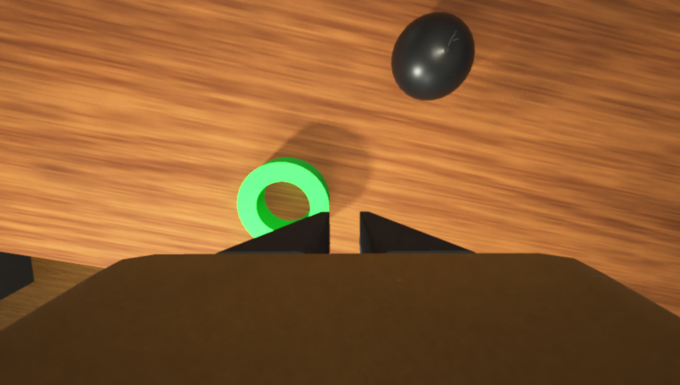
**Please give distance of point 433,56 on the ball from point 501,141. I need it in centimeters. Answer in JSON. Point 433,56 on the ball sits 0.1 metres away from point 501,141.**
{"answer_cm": 10}

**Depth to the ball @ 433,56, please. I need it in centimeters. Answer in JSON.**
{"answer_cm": 14.2}

